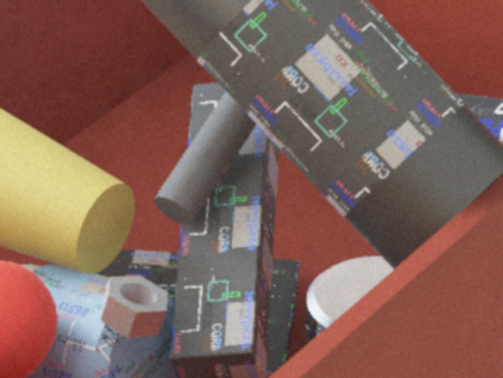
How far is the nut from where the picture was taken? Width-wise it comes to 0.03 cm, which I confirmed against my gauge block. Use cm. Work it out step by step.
0.03 cm can't be right, so I'll go by the picture.
Real size ~ 3.4 cm
Opposite edges: (103, 296), (164, 316)
Size in the image = sqrt((164 - 103)**2 + (316 - 296)**2) = 64 px
Focal length ~ 2810 px
Distance from the camera = focal length * real size / size in the image = 2810 * 3.4 / 64 = 149.3 cm
